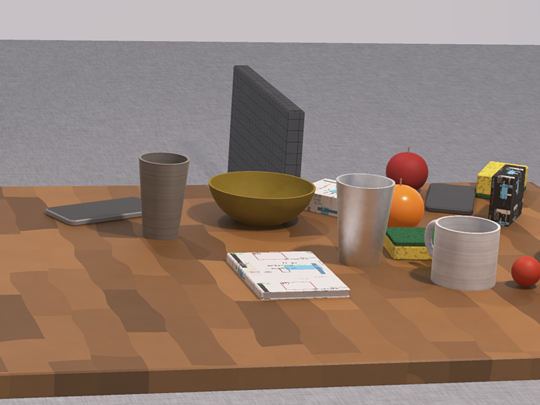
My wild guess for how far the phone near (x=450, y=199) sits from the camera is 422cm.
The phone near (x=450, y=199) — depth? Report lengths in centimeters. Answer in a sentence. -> The camera is separated from the phone near (x=450, y=199) by 321cm.
